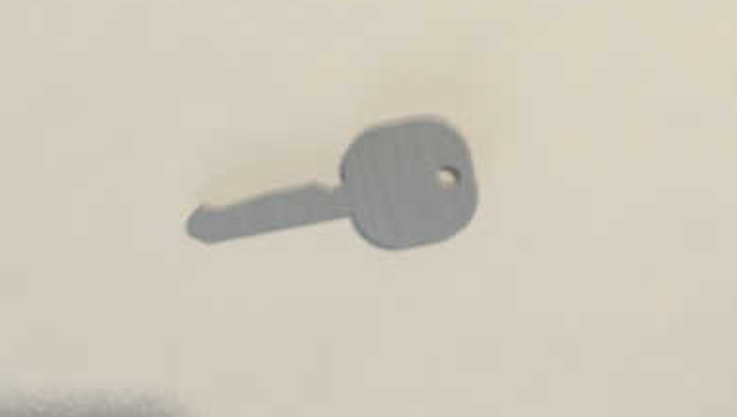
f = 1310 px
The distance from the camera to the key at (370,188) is 0.219 m.
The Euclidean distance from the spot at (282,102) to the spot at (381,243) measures 0.029 m.
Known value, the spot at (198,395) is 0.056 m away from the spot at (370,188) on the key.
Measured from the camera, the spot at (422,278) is 0.242 m away.
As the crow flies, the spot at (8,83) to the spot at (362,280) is 0.072 m.
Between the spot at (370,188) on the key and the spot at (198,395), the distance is 0.056 m.
